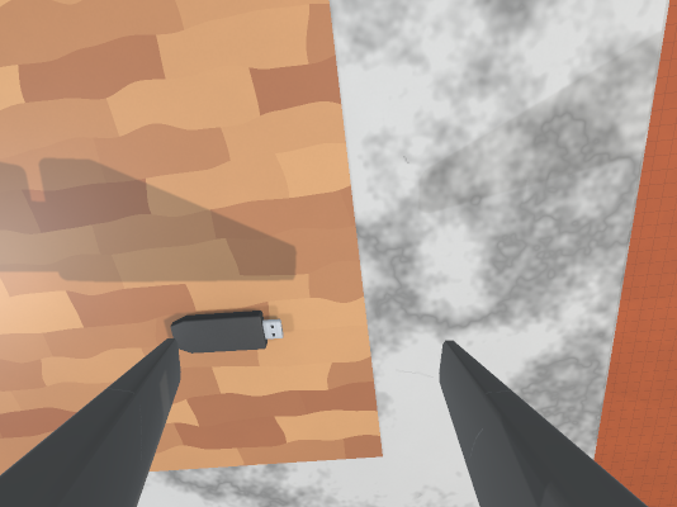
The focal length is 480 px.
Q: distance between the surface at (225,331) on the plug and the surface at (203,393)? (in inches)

1.5 in

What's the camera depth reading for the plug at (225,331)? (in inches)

7.2 in

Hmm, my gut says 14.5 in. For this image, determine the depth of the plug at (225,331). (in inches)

7.2 in

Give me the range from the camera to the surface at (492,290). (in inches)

7.1 in

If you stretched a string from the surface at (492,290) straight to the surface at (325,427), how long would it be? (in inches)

3.6 in

